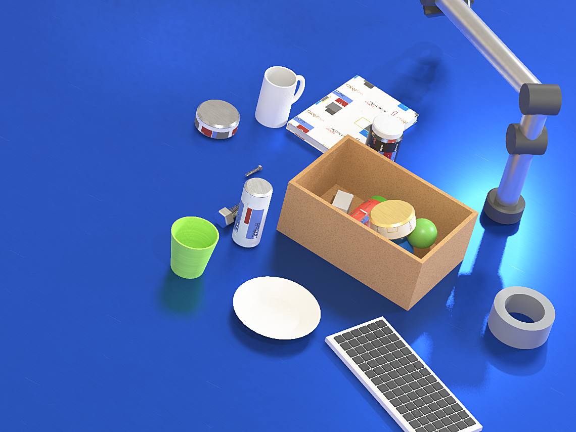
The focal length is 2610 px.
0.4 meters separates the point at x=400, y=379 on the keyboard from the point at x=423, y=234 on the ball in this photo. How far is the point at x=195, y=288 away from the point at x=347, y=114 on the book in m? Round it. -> 0.8 meters
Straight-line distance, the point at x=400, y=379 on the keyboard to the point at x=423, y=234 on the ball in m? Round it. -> 0.4 meters
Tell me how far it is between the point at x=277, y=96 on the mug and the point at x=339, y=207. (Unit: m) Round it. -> 0.4 meters
